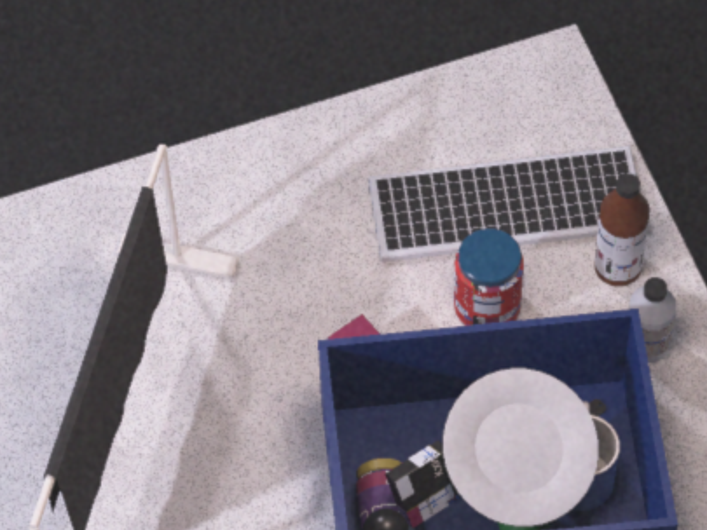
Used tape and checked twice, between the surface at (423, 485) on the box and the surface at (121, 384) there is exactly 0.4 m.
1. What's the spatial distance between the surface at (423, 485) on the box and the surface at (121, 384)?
0.4 m
